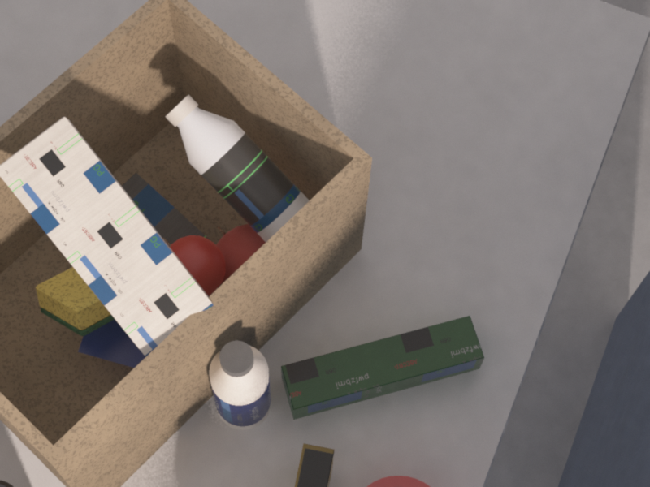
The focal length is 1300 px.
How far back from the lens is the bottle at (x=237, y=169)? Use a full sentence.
Relative to the camera, the bottle at (x=237, y=169) sits at a depth of 119.1 centimeters.

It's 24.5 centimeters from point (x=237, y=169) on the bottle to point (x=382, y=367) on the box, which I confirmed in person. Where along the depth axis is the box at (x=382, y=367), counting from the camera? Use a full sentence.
The box at (x=382, y=367) is at a depth of 126.8 centimeters.

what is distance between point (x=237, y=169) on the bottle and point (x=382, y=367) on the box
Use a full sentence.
Between point (x=237, y=169) on the bottle and point (x=382, y=367) on the box, the distance is 24.5 centimeters.

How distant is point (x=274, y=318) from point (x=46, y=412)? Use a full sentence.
The 3D distance between point (x=46, y=412) and point (x=274, y=318) comes to 24.4 centimeters.

